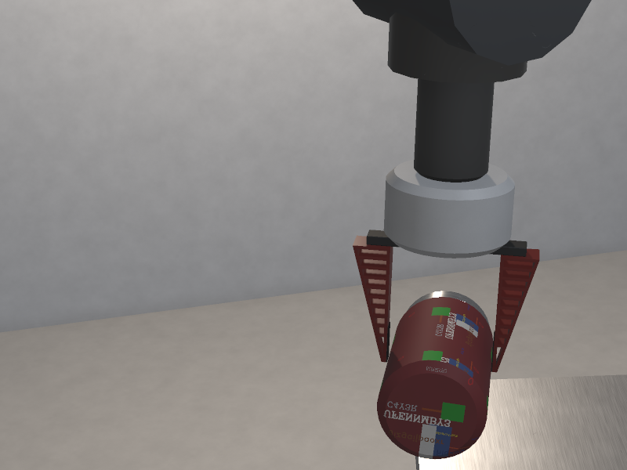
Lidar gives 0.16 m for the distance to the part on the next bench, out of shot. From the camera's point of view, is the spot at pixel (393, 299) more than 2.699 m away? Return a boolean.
True
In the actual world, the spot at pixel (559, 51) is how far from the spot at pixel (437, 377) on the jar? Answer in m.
2.714
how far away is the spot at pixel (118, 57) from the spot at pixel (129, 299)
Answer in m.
0.687
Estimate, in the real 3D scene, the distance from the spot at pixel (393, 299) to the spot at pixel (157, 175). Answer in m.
0.736
